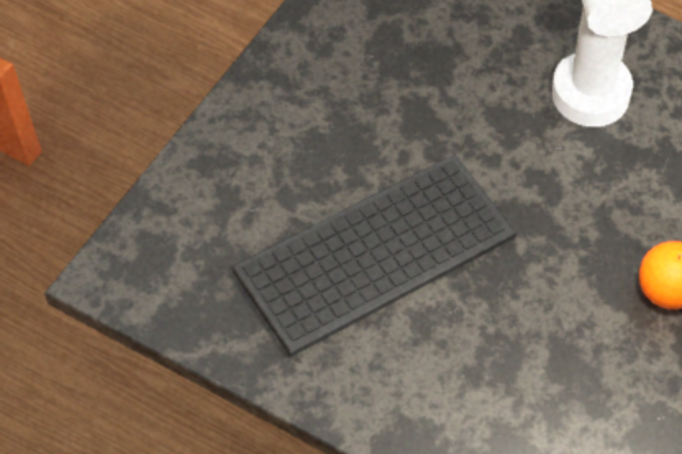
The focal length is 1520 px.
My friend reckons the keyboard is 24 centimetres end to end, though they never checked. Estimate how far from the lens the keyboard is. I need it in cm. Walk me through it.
Real size: about 29.7 cm
Opposite edges: (261, 311), (484, 193)
Size in pixels = sqrt((484 - 261)^2 + (311 - 193)^2) = 252 px
Distance from the camera = focal length * real size / size in pixels = 1520 * 29.7 / 252 = 179.1 cm
